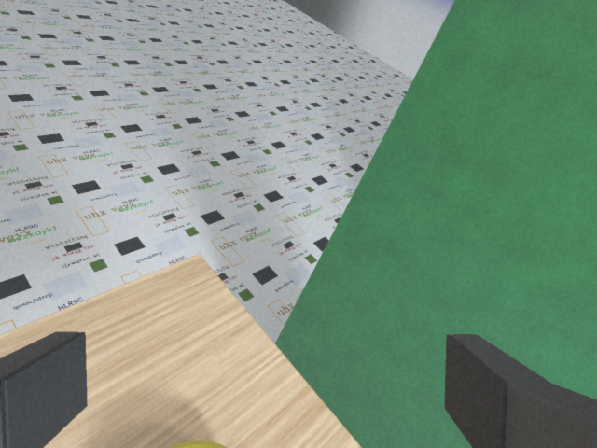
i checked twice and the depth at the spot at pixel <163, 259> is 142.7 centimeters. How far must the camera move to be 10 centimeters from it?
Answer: 132.7 centimeters
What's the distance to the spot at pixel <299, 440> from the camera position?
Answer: 32.9 centimeters
